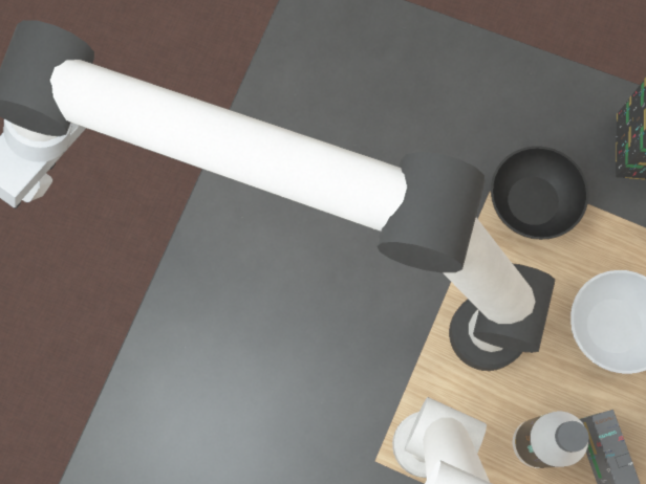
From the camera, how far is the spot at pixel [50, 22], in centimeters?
204
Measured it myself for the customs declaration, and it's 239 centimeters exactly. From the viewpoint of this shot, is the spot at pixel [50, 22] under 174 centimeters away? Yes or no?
no
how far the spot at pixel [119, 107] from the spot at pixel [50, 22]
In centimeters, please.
167
